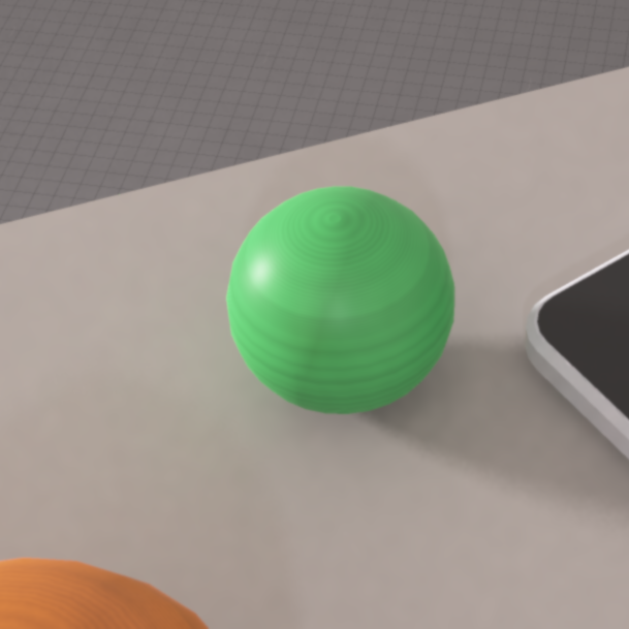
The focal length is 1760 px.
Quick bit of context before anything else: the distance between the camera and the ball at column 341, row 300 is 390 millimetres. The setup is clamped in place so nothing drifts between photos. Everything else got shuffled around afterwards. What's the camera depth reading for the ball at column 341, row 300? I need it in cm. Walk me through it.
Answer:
Depth = 39.0 cm (as stated)
So the depth is 39.0 cm.
